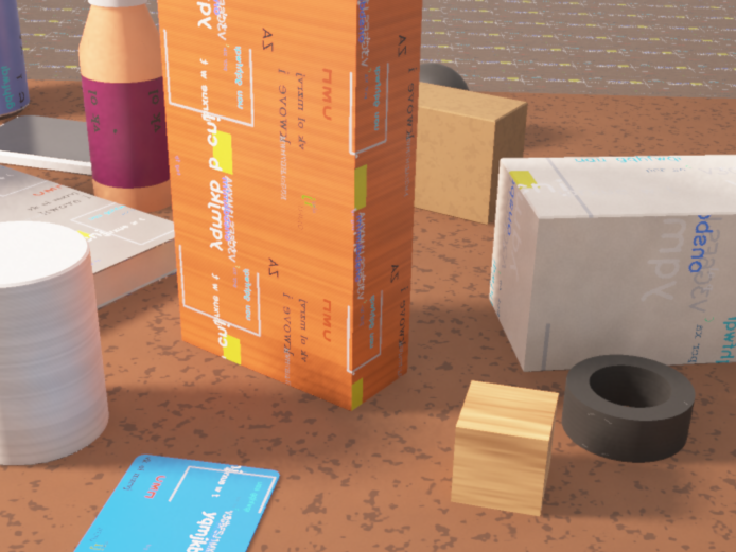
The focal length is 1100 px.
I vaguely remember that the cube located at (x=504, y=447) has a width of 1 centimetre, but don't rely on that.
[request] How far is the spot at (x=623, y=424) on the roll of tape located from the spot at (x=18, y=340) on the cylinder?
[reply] 22 centimetres
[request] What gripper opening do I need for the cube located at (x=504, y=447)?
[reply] 3 centimetres
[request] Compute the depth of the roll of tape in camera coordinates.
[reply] 41 centimetres
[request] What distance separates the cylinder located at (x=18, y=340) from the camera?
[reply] 37 centimetres
